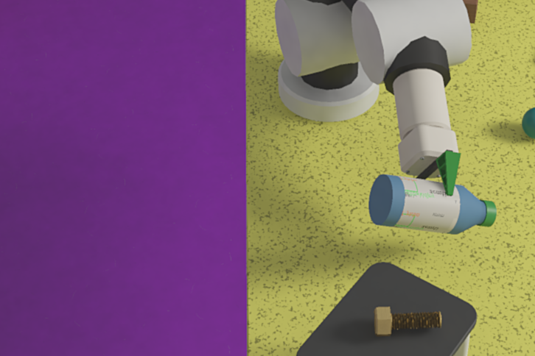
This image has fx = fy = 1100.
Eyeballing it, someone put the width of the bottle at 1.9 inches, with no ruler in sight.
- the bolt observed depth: 40.3 inches.
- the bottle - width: 2.1 inches.
